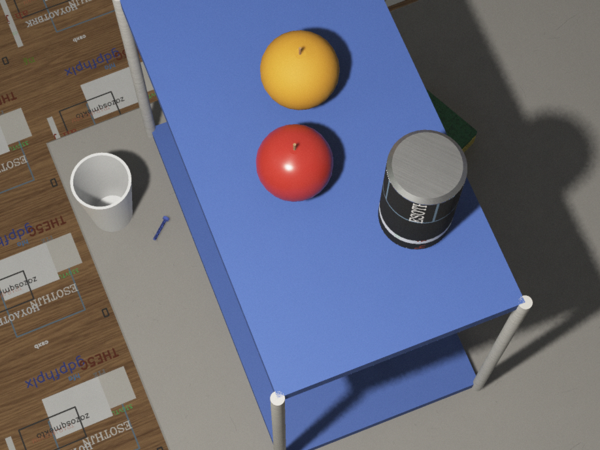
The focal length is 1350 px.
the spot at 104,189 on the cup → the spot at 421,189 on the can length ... 56 centimetres.
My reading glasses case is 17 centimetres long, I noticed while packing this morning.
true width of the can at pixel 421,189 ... 6.3 centimetres.
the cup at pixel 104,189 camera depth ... 154.9 centimetres.
